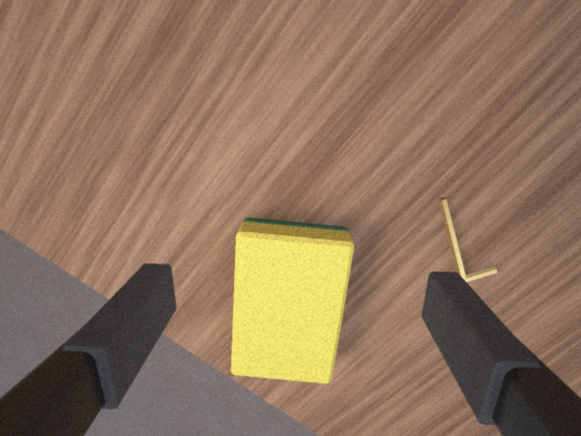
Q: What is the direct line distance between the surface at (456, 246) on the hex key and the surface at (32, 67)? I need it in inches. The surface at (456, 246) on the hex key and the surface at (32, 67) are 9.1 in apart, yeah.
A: 9.1 in
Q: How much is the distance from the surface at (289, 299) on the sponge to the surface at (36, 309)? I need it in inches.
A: 20.8 in
